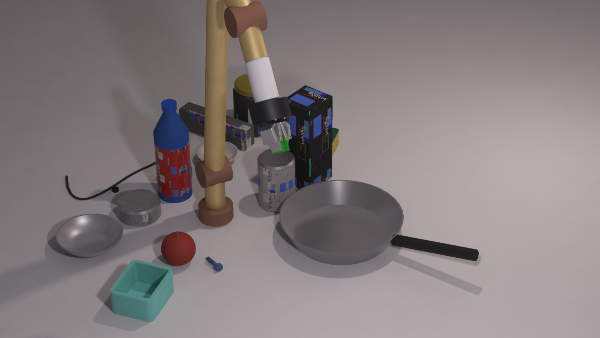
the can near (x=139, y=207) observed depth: 2.7m
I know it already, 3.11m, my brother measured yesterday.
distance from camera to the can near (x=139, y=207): 3.11m
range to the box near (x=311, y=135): 3.13m
